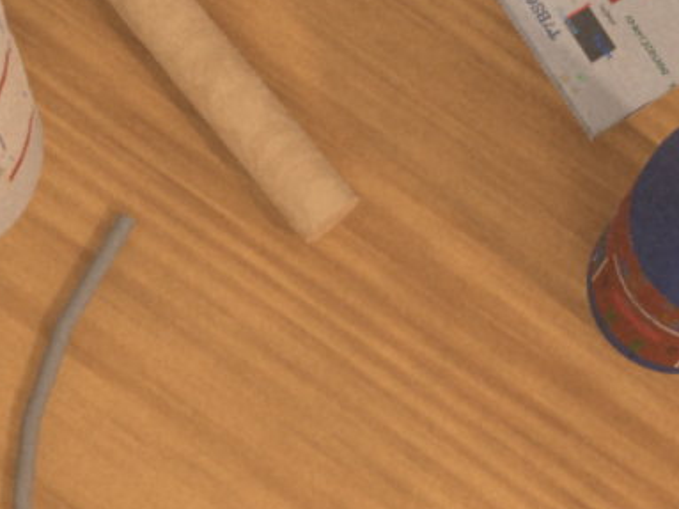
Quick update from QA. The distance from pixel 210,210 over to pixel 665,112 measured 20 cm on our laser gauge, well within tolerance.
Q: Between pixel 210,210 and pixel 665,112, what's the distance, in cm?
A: 20 cm.
